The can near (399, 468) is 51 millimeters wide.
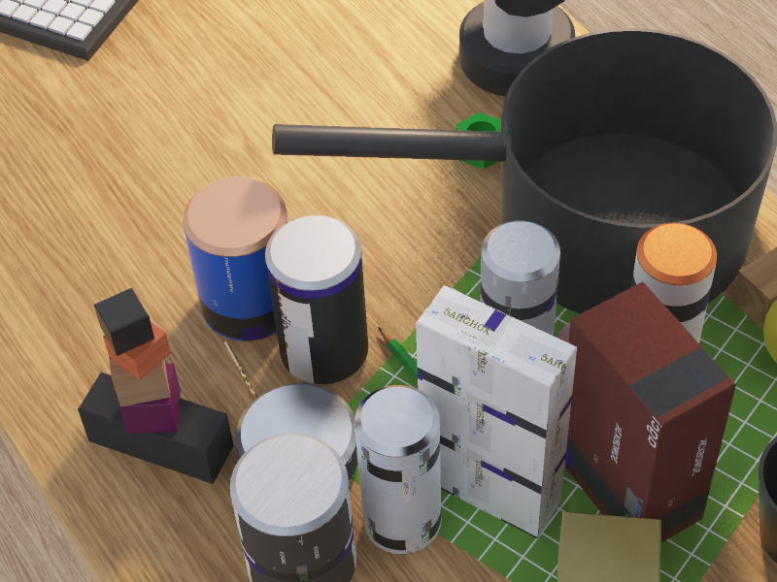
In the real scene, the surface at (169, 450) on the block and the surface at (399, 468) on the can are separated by 196 millimeters, point to point.
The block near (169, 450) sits 1083 millimeters from the camera.
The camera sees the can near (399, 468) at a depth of 966 millimeters.
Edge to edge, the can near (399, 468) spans 51 millimeters.
